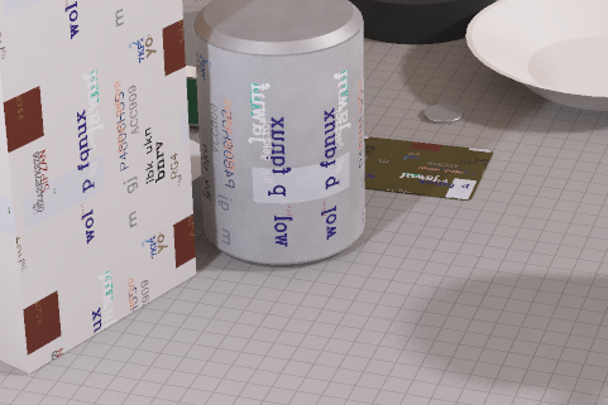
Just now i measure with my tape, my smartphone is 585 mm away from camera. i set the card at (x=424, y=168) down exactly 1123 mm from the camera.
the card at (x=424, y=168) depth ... 1123 mm
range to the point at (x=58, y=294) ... 952 mm
